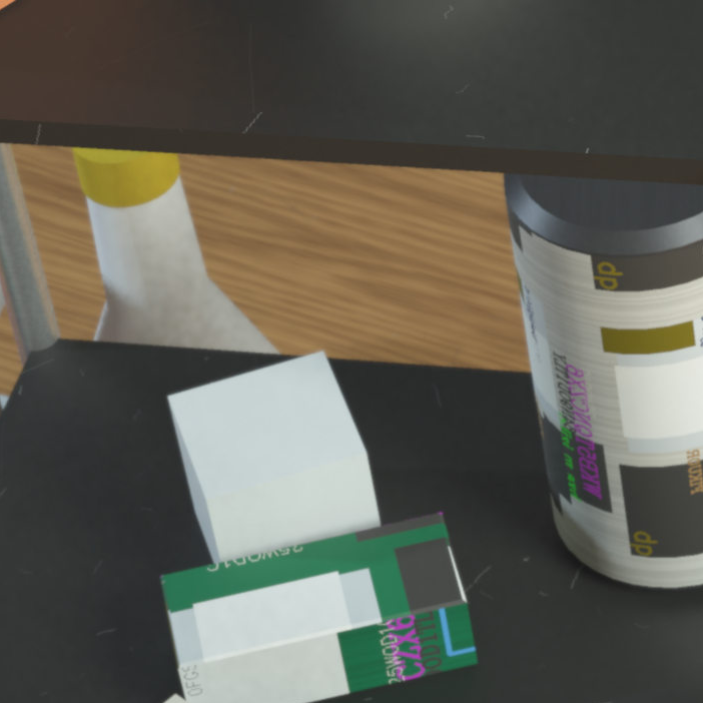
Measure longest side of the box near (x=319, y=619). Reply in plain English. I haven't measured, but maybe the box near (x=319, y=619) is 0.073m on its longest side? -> The overall length of the box near (x=319, y=619) works out to 0.074m.
